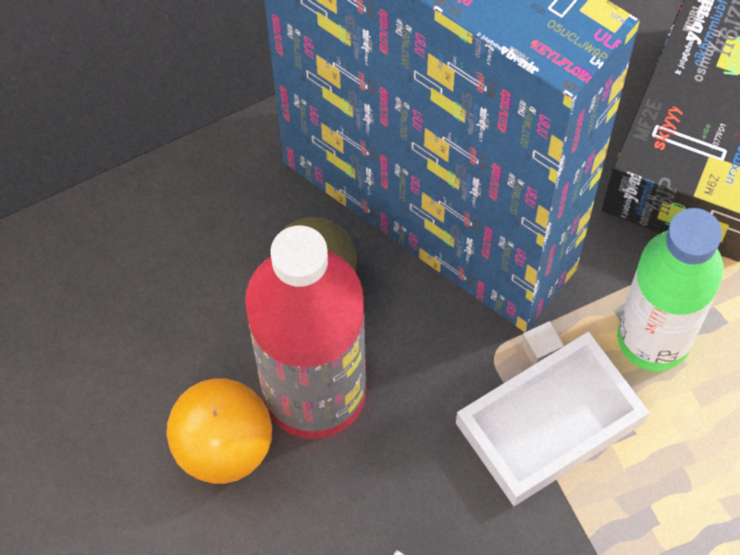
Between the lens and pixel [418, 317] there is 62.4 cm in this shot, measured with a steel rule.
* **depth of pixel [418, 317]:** 62.4 cm
